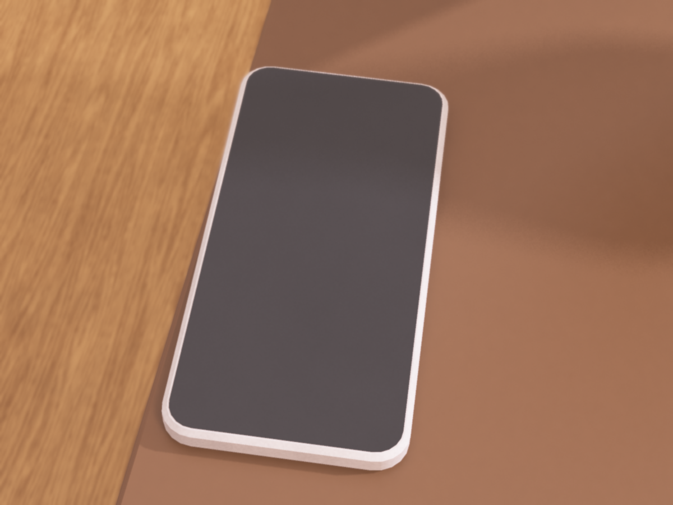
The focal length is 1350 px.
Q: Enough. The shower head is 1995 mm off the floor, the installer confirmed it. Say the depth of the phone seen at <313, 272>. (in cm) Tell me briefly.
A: 40.4 centimeters, roughly.
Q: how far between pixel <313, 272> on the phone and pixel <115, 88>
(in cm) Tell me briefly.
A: They're about 136.3 centimeters apart.
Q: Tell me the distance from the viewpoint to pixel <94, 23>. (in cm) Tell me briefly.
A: About 179.2 centimeters from the camera.
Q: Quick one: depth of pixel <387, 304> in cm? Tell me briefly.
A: I'd estimate 39.8 centimeters.
